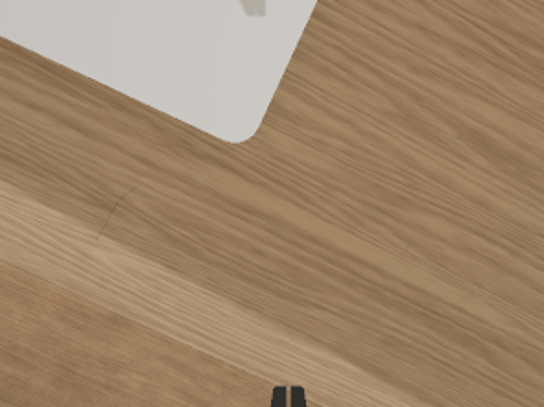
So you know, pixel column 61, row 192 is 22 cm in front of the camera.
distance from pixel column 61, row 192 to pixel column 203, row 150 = 5 cm.
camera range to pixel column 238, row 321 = 23 cm.
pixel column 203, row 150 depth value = 21 cm.
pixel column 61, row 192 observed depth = 22 cm.
